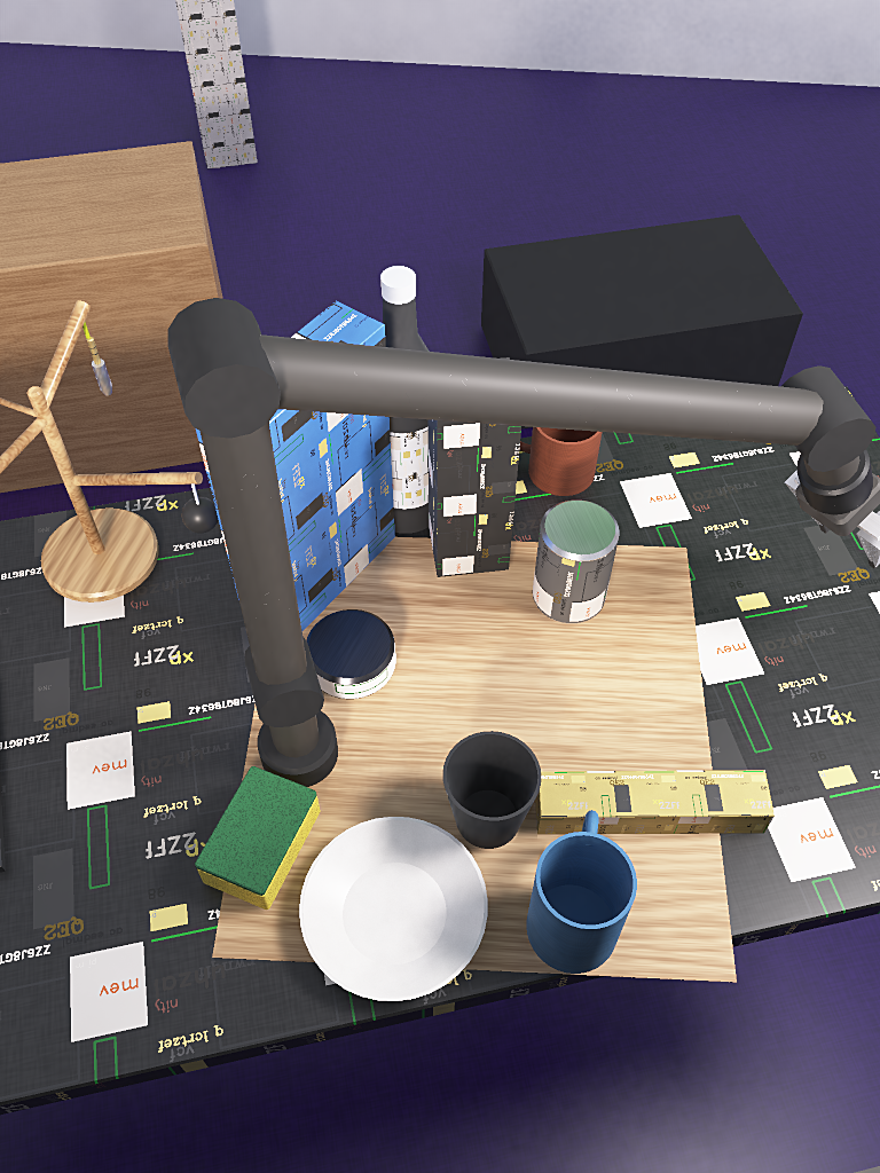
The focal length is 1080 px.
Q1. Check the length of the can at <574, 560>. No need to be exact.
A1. close to 12 centimeters

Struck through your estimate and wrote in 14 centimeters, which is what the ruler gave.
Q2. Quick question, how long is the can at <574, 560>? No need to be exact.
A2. The answer is 14 centimeters.

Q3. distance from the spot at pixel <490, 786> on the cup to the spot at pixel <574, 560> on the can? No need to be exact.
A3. It comes to 25 centimeters.

